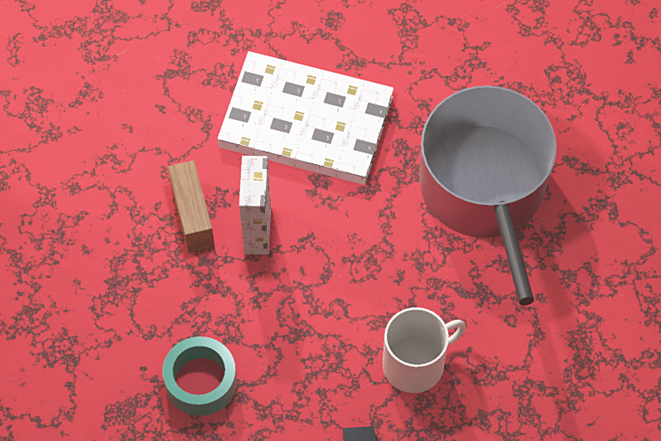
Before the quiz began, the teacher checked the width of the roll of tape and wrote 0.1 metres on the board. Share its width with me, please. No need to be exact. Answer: 0.1 metres.
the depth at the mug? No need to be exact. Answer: 2.5 metres.
